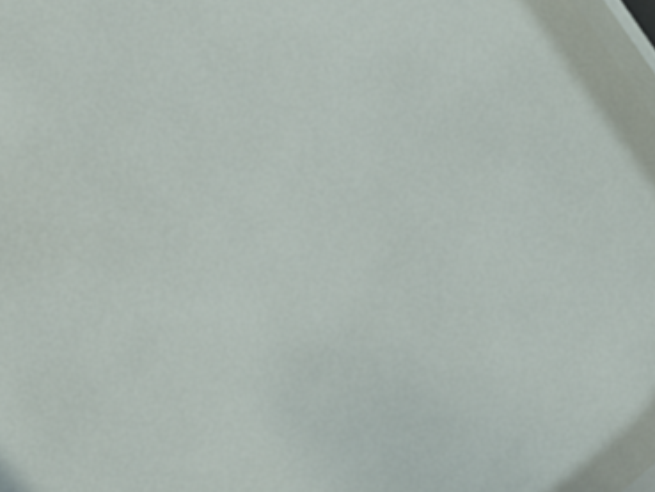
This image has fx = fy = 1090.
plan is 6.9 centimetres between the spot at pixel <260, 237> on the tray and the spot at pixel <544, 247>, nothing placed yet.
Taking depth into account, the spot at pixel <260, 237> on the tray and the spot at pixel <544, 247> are 5.1 centimetres apart.
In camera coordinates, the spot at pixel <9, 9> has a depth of 17.7 centimetres.
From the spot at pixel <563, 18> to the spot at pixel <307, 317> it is 7 centimetres.
